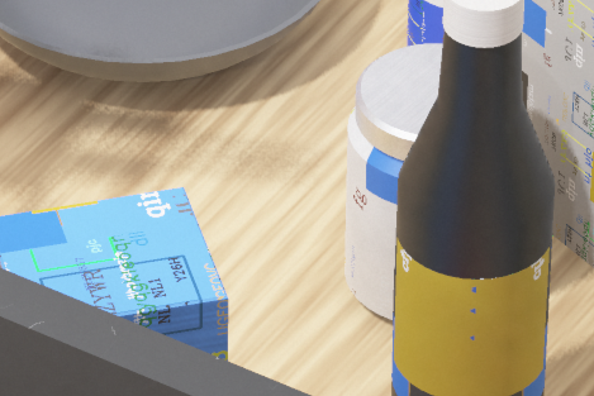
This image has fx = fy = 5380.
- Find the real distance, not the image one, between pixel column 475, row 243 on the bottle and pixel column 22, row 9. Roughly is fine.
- 0.4 metres.
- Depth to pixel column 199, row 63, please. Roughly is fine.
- 2.3 metres.
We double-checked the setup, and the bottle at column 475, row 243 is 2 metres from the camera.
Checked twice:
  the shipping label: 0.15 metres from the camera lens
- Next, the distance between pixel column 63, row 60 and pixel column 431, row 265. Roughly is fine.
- 0.3 metres.
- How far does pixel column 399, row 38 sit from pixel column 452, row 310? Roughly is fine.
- 0.3 metres.
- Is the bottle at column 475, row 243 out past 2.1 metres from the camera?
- No.
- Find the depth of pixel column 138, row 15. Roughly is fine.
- 2.3 metres.
